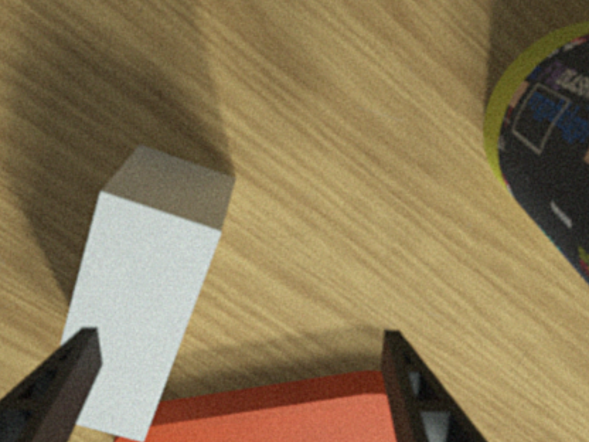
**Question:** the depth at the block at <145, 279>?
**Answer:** 15.9 centimetres or so.

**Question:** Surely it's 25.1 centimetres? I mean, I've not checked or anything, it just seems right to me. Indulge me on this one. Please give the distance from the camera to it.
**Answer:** The depth is 15.9 centimetres.

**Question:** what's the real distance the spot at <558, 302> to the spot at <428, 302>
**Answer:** The distance is about 5.1 centimetres.

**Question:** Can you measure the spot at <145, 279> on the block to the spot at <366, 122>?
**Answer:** It comes to 8.5 centimetres.

